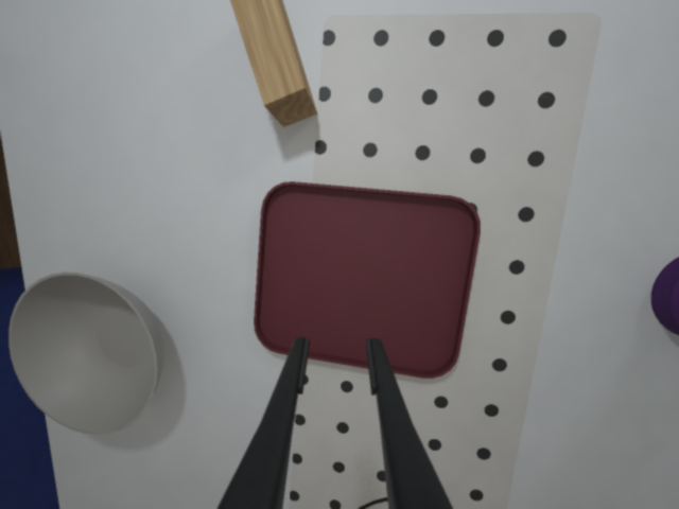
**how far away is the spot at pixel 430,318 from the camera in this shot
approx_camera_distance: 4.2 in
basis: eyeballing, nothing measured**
about 10.8 in

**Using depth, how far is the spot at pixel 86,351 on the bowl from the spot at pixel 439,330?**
about 17.6 in

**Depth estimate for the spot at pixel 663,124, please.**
about 9.1 in

